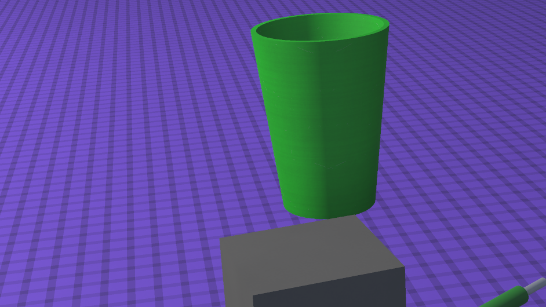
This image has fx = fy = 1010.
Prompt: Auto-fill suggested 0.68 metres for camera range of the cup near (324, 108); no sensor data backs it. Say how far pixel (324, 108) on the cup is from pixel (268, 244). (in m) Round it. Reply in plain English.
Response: Roughly 0.15 metres.

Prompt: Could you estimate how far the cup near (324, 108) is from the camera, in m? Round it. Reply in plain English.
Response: 0.53 metres or so.

